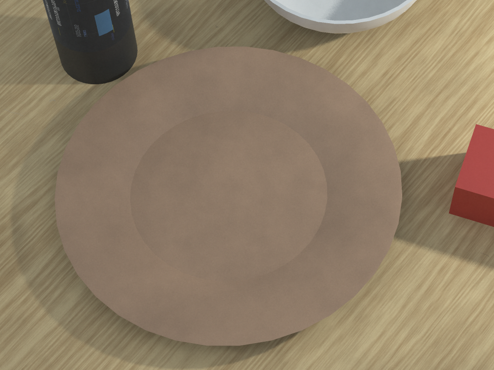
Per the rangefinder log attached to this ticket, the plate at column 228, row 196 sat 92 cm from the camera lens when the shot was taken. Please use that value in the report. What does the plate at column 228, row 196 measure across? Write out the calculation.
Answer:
Depth = 92.0 cm (your figure)
Endpoints: (54, 196), (402, 196)
Span in pixels = 402 − 54 = 348 px
Focal length ≈ 1150 px
Actual span = depth × span in pixels / focal length = 92.0 × 348 / 1150 = 27.8 cm
